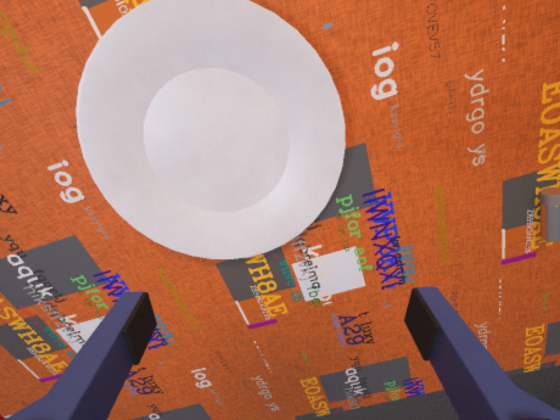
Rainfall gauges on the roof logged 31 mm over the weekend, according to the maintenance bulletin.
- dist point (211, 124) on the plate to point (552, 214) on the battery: 387 mm
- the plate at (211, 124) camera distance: 277 mm
